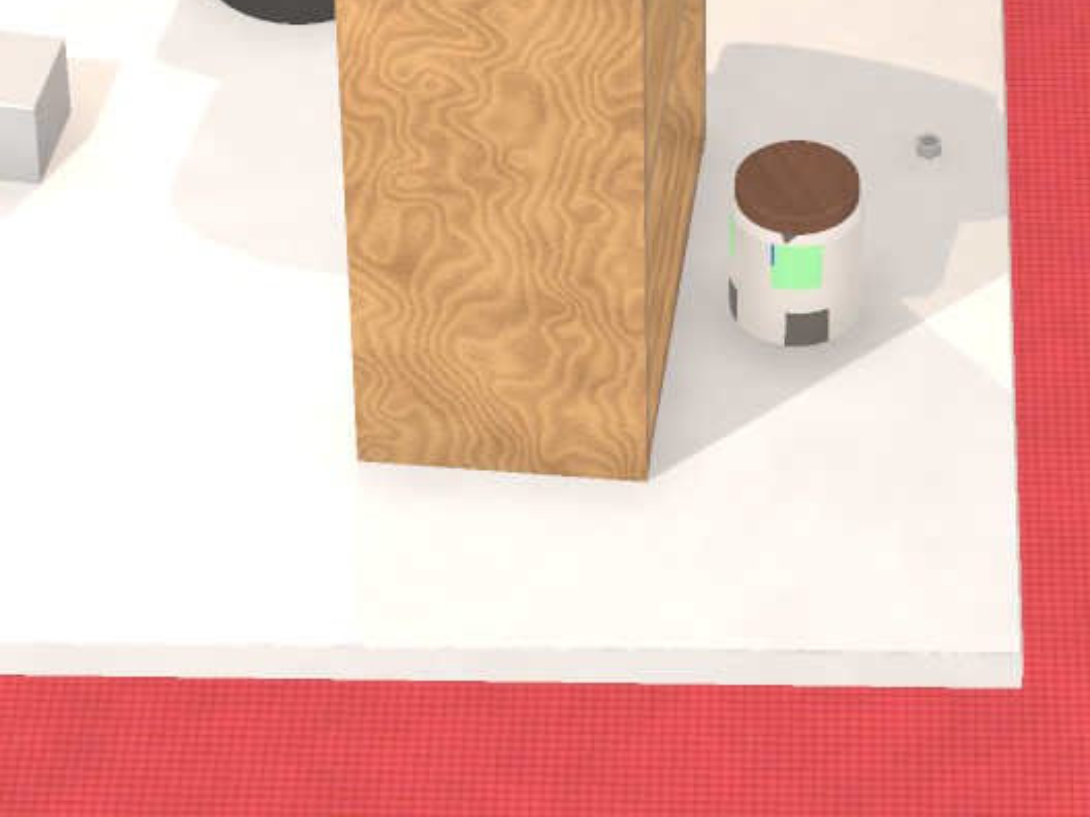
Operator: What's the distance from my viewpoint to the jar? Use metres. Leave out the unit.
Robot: 3.6
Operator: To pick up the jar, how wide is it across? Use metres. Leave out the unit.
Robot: 0.08
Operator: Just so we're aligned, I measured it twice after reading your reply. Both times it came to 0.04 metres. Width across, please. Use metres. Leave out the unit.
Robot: 0.04
